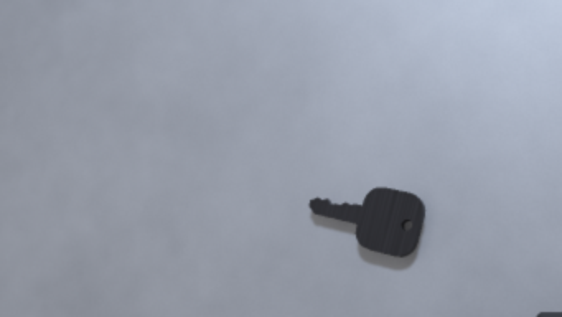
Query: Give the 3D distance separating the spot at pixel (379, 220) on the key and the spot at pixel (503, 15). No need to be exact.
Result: about 0.09m
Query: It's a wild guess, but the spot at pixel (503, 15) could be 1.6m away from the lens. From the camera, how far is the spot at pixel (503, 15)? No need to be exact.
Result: about 0.27m
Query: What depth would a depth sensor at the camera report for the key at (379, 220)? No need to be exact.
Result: about 0.27m
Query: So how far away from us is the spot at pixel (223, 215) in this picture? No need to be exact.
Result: about 0.3m
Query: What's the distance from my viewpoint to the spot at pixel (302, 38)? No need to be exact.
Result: about 0.31m
